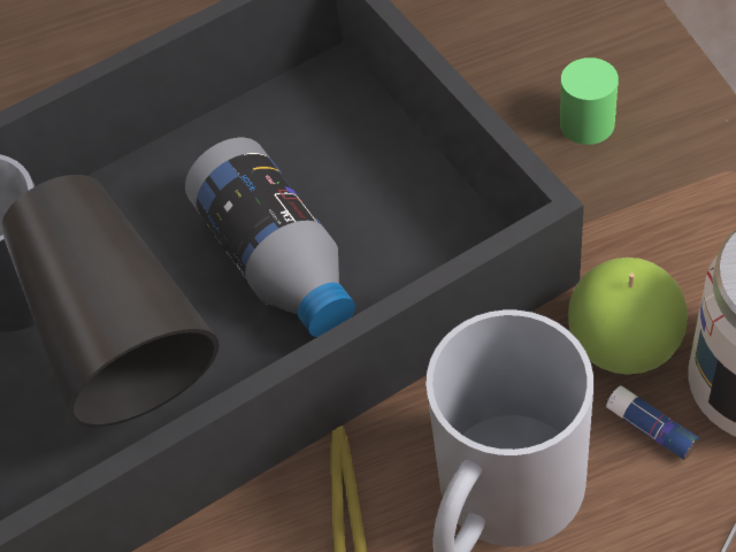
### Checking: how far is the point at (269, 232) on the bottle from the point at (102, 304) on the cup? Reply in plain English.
The straight-line distance between the point at (269, 232) on the bottle and the point at (102, 304) on the cup is 0.129 metres.

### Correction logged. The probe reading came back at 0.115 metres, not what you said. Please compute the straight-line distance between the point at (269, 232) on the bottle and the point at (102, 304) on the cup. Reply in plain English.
The direct distance between the point at (269, 232) on the bottle and the point at (102, 304) on the cup works out to 0.115 metres.

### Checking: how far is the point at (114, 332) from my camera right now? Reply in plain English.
Seen from the camera, the point at (114, 332) lies at a depth of 0.554 metres.

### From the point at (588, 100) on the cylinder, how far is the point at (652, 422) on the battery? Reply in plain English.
The segment joining the point at (588, 100) on the cylinder and the point at (652, 422) on the battery has a length of 0.184 metres.

